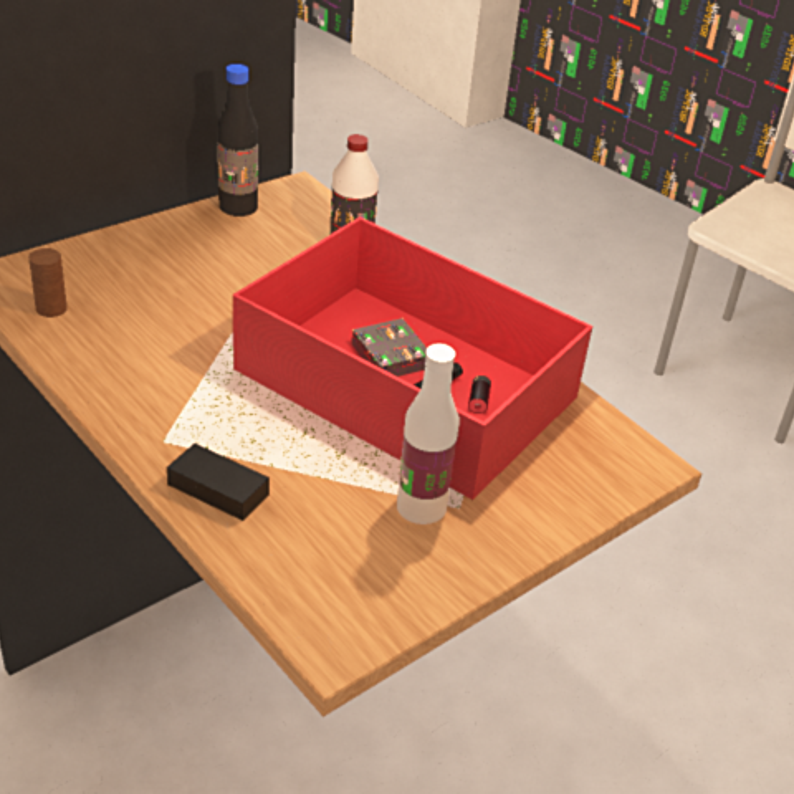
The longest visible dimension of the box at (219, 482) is 0.12 m.
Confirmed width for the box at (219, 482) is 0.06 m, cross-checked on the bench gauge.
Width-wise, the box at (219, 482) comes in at 0.06 m.
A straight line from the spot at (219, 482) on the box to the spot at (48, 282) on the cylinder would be 0.44 m long.
